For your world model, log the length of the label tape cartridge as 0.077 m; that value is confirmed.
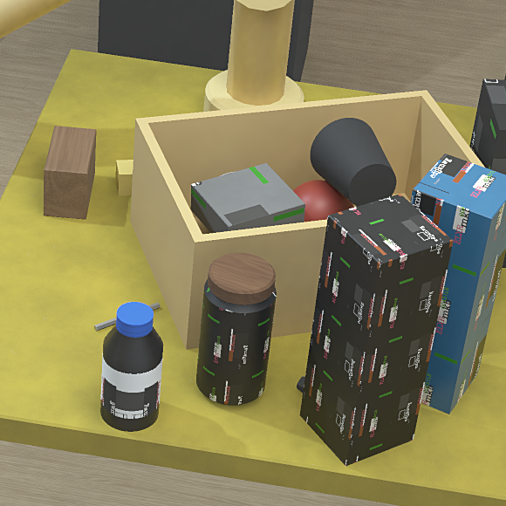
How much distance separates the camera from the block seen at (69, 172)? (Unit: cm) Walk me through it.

Physical size ≈ 9.5 cm
Edges: (65, 217), (73, 127)
Size in pixels = √((73 - 65)² + (217 - 127)²) = 90 px
Focal length ≈ 1610 px
Distance = focal length × physical size / size in pixels = 1610 × 9.5 / 90 = 169.9 cm
